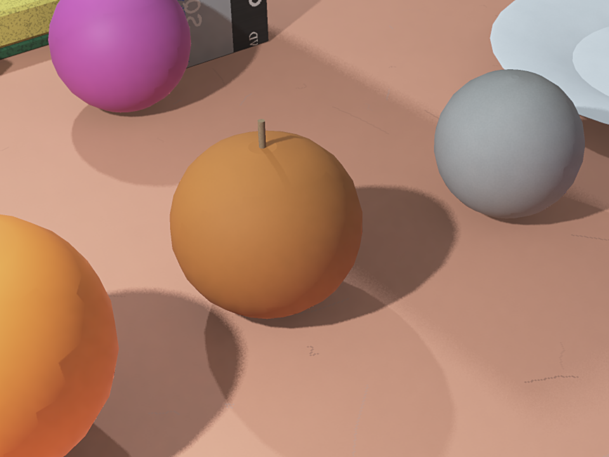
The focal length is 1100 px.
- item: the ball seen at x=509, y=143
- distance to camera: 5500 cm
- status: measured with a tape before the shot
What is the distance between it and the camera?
Roughly 41.4 cm. The 5500 cm figure must have the wrong number or unit.
